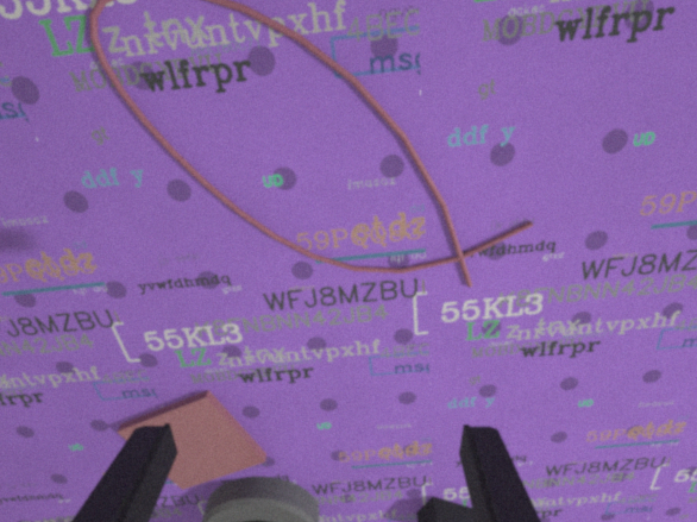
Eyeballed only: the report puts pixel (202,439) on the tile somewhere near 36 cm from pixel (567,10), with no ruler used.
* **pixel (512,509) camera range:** 9 cm
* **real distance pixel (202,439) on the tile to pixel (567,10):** 32 cm
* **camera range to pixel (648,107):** 20 cm
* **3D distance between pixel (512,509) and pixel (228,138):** 18 cm
